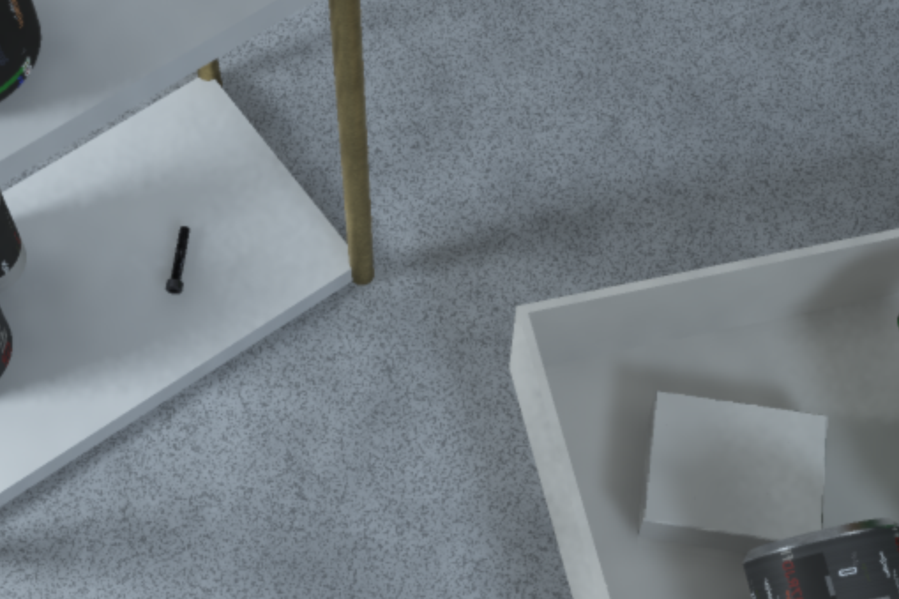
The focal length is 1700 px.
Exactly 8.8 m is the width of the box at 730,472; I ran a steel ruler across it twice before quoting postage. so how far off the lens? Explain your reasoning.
8.8 m can't be right, so I'll go by the picture.
True size ≈ 8.8 cm
Endpoints: (646, 464), (824, 490)
Size in pixels = √((824 - 646)² + (490 - 464)²) = 180 px
Depth = focal length × true size / size in pixels = 1700 × 8.8 / 180 = 83.1 cm
